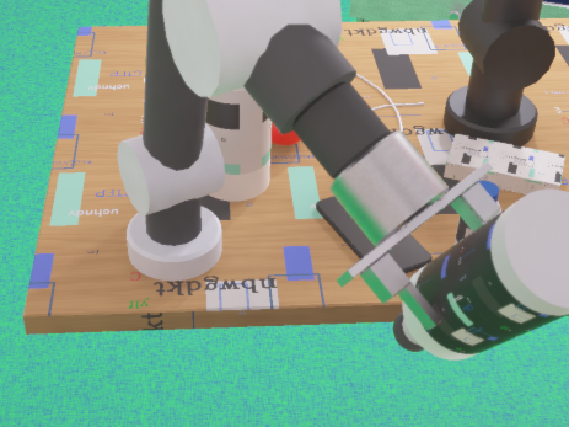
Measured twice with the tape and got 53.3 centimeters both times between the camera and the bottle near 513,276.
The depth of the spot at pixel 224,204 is 125.8 centimeters.
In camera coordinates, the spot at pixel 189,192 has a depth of 107.6 centimeters.
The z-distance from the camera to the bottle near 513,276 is 53.3 centimeters.
